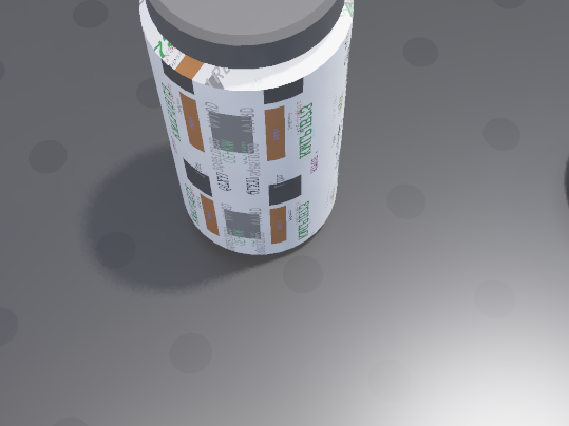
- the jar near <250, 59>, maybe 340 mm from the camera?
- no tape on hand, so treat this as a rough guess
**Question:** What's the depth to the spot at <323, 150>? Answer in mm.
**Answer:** 311

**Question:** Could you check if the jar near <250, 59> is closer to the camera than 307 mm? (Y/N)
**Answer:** Y.

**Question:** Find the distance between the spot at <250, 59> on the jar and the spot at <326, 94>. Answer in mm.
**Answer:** 38

